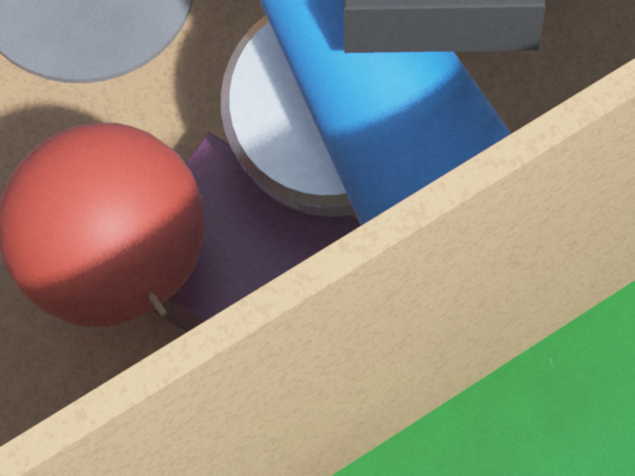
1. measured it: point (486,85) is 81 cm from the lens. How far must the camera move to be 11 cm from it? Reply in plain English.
That comes to 70 cm.
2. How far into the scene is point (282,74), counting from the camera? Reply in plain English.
Along the camera's viewing axis, point (282,74) is 72.8 cm out.
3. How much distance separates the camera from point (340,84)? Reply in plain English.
In camera coordinates, point (340,84) has a depth of 66.7 cm.
